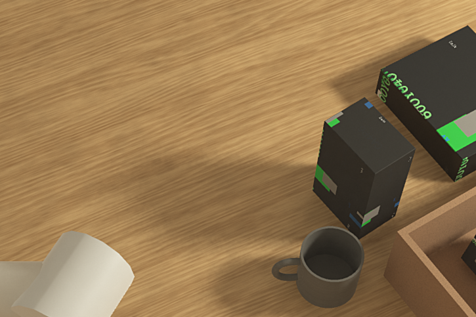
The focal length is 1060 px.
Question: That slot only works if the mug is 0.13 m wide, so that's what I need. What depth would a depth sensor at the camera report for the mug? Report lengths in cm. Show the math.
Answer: Physical size ~ 9.0 cm
Endpoints: (301, 246), (356, 286)
Apparent size = sqrt((356 - 301)**2 + (286 - 246)**2) = 68 px
Depth = focal length * physical size / apparent size = 1060 * 9.0 / 68 = 140.3 cm
